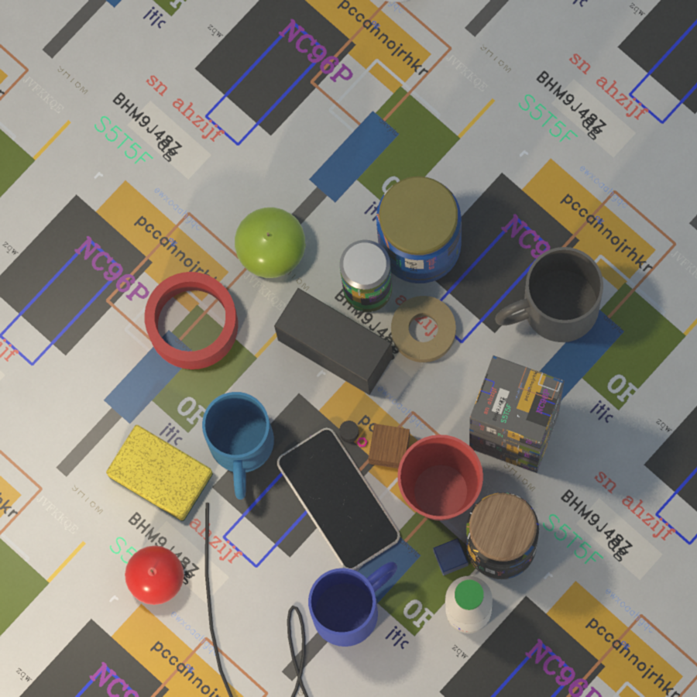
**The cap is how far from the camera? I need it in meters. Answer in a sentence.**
It's roughly 3.97 m from the lens.

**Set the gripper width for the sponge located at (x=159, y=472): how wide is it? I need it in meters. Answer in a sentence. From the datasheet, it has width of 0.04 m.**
You said it's 0.04 m.

